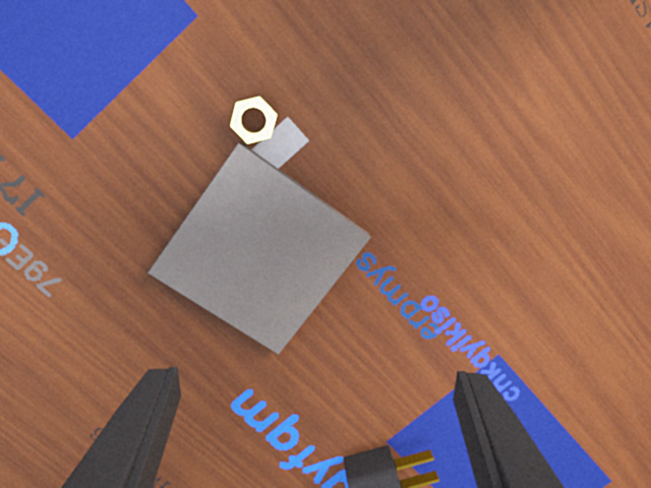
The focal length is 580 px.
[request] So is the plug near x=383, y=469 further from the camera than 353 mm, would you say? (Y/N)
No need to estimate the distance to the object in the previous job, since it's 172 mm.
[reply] N
